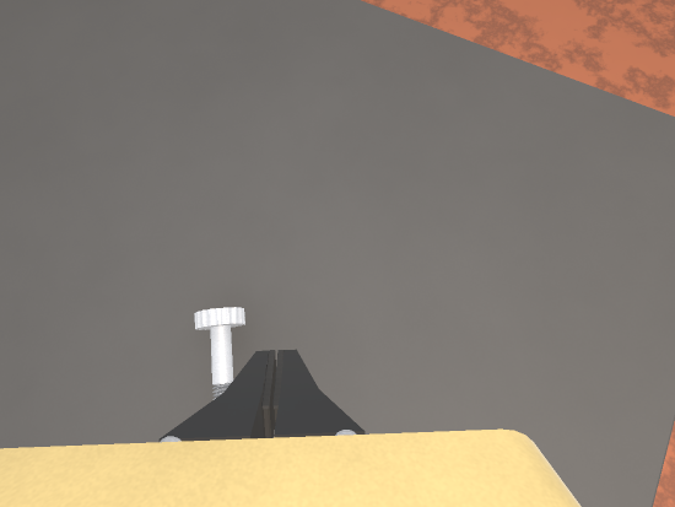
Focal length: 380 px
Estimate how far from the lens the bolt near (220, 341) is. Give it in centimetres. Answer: 14.2 centimetres
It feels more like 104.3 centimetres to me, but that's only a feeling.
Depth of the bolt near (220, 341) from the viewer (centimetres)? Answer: 14.2 centimetres
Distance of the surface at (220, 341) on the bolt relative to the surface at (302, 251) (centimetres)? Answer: 5 centimetres
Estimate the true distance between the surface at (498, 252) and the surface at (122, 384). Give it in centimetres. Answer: 16.4 centimetres
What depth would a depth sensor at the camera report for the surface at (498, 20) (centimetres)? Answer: 104.8 centimetres
